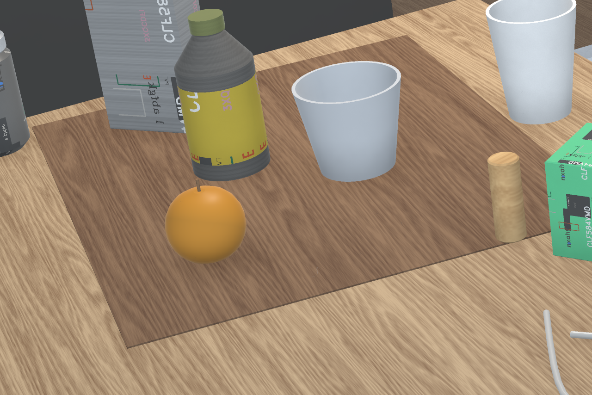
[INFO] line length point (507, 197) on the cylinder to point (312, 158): 26 centimeters
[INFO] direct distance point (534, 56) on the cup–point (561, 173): 24 centimeters
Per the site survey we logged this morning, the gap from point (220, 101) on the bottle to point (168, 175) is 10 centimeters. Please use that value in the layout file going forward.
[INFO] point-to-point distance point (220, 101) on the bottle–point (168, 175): 10 centimeters
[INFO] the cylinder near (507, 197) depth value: 127 centimeters
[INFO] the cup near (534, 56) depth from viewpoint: 145 centimeters
